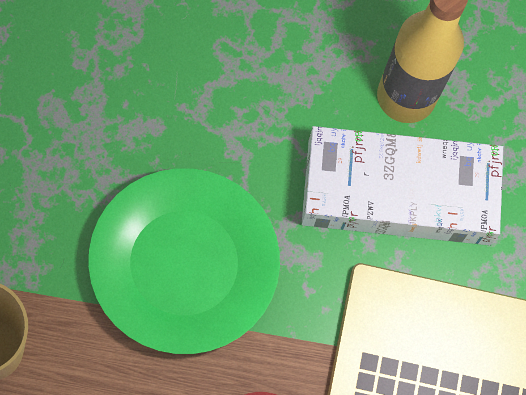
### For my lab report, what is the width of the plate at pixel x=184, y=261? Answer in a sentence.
For the plate at pixel x=184, y=261, the width is 0.18 m.

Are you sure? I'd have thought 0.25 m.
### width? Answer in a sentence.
The plate at pixel x=184, y=261 has a width of 0.18 m.

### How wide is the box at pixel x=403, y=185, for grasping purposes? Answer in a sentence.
The box at pixel x=403, y=185 measures 0.1 m across.

